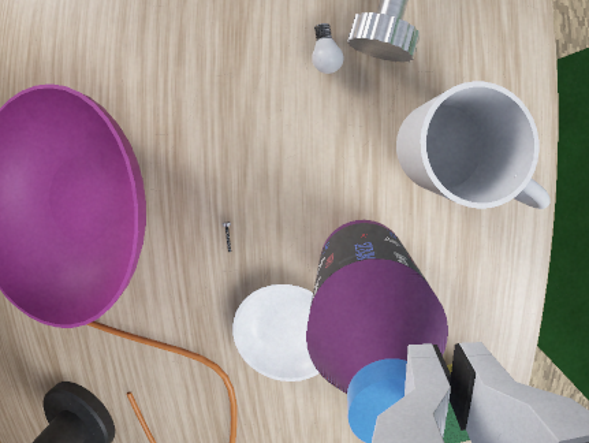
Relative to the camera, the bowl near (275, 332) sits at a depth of 0.32 metres.
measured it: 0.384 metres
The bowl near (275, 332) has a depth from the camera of 0.384 metres.
